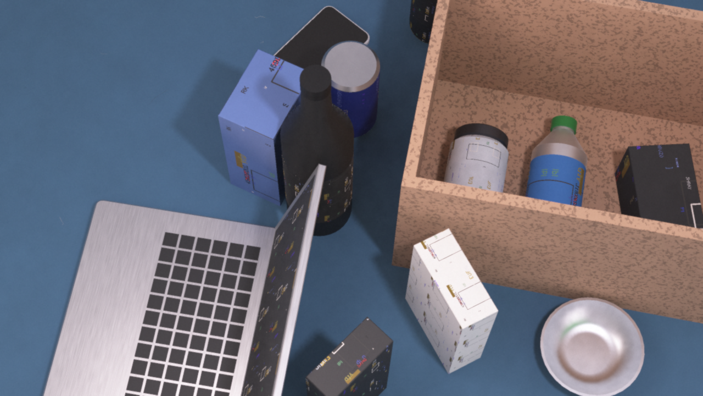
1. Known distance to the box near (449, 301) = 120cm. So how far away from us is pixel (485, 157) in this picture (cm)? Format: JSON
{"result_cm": 136.8}
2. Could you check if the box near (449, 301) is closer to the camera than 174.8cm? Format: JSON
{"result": true}
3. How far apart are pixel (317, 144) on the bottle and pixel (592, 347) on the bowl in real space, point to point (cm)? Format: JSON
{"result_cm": 39.7}
